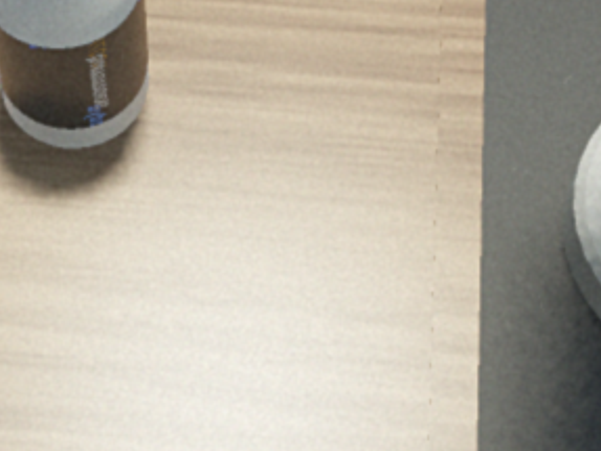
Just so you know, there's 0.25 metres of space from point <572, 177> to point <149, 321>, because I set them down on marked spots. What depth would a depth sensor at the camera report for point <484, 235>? That's 0.676 metres.
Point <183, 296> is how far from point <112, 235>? 0.025 metres
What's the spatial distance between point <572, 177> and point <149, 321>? You said it's 0.25 metres.
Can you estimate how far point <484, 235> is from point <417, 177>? It comes to 0.193 metres.
